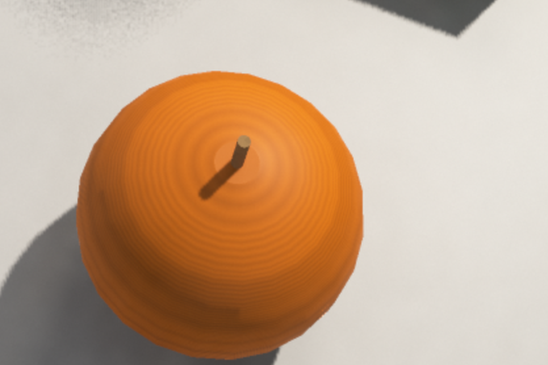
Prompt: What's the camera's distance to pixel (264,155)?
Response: 20.8 cm.

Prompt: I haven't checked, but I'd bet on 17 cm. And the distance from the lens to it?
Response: 20.8 cm.

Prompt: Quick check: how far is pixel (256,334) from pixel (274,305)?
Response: Straight line: 0.8 cm.

